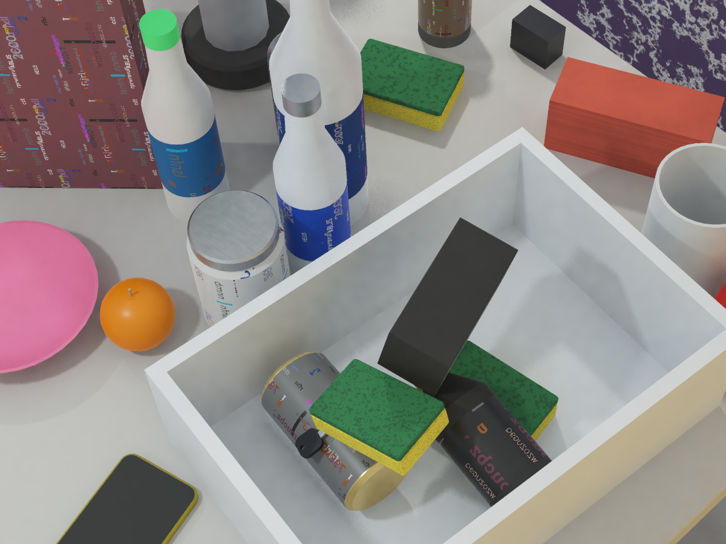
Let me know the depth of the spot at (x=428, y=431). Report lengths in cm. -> Close to 94.7 cm.
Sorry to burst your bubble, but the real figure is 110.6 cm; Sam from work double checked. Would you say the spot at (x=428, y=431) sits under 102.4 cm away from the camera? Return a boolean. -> False
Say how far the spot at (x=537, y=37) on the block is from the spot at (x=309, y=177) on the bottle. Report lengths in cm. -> It comes to 41.3 cm.
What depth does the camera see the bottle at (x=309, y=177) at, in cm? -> 120.8 cm.
